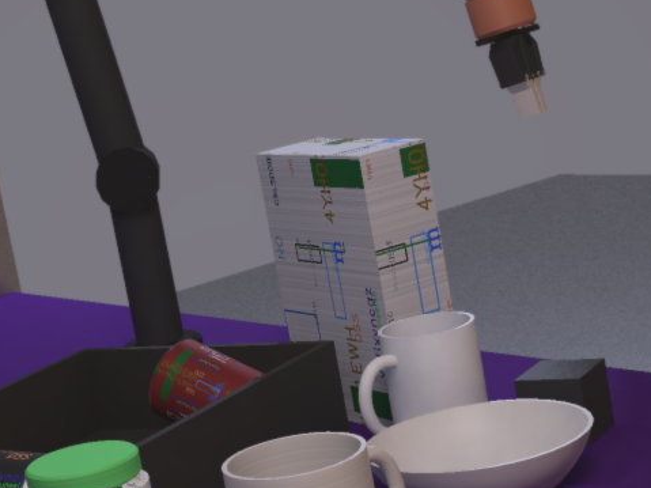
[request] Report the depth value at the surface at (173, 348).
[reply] 144.5 centimeters
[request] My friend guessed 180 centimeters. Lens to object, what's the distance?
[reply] 144.5 centimeters
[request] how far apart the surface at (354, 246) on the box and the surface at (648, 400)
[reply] 25.5 centimeters
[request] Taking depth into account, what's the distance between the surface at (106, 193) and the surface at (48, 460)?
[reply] 62.5 centimeters
